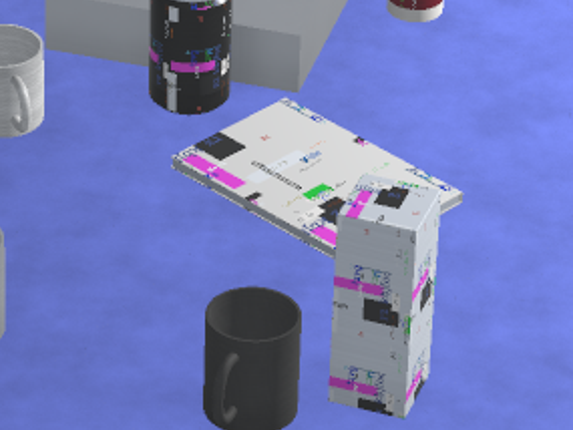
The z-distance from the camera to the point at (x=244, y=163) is 3.52 meters.
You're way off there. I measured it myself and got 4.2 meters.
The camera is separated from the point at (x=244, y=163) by 4.2 meters.
